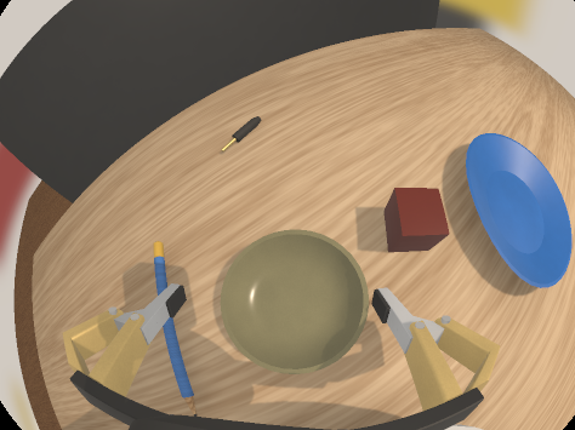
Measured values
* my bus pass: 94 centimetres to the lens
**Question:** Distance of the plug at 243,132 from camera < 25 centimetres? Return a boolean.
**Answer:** true

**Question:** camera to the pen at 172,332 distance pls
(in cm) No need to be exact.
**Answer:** around 12 centimetres

